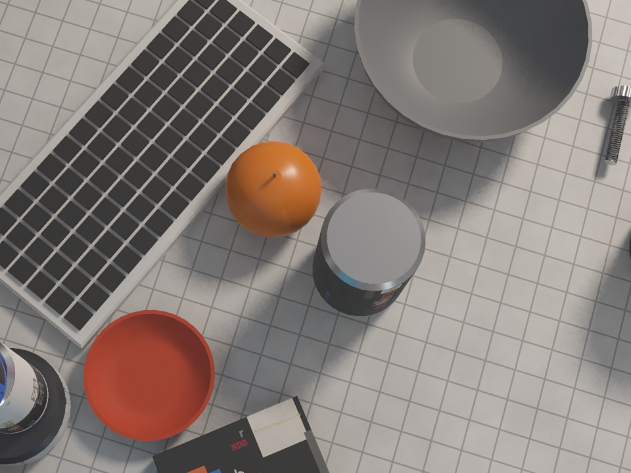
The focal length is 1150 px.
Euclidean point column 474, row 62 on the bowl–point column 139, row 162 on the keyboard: 11.4 in
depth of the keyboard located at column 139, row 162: 35.7 in
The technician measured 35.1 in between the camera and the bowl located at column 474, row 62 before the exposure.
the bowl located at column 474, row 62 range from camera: 35.1 in
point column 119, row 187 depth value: 33 in
